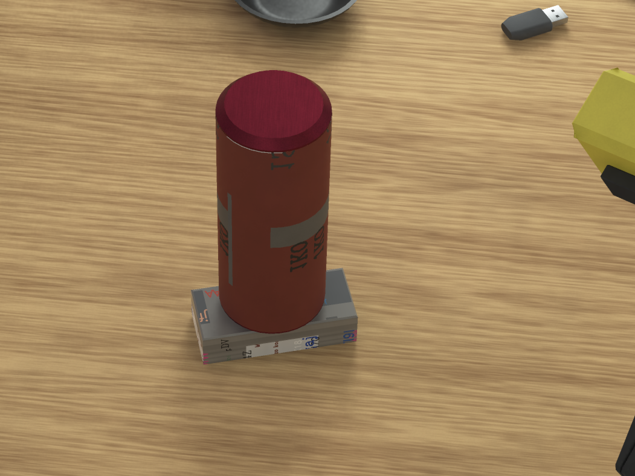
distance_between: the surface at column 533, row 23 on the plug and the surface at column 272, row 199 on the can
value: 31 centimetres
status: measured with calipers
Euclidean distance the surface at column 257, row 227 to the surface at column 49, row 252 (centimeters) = 16
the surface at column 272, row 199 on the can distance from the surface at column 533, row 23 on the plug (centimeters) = 31
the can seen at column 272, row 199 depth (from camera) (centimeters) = 92
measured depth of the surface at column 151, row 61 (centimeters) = 115
